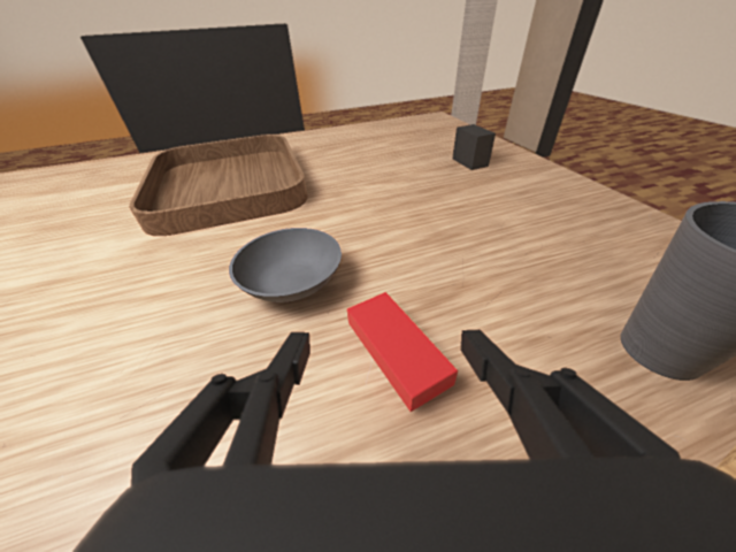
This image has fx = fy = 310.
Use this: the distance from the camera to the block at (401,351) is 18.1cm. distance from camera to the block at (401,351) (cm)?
18.1
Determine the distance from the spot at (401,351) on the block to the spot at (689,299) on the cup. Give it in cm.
14.3
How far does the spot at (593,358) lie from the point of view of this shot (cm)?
19.1
